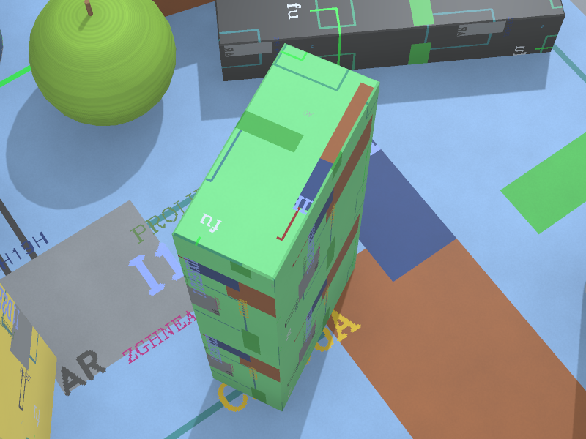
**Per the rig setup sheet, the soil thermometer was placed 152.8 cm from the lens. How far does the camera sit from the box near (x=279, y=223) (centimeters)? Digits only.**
33.4

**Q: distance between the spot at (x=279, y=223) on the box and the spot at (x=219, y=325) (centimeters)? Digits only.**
8.5

